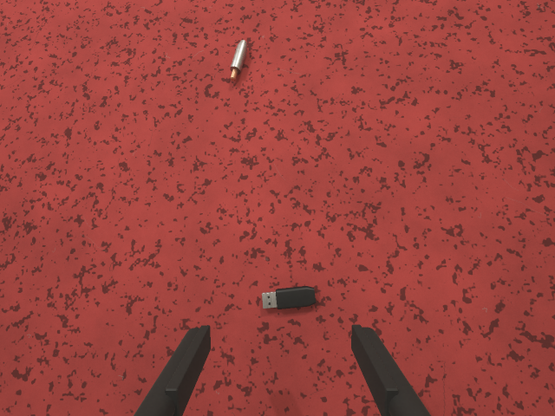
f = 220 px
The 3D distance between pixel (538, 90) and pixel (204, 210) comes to 33.1 cm.
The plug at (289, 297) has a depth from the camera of 18.4 cm.
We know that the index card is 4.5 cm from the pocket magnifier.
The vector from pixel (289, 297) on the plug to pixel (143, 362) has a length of 13.5 cm.
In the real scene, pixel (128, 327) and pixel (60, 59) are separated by 30.9 cm, point to point.
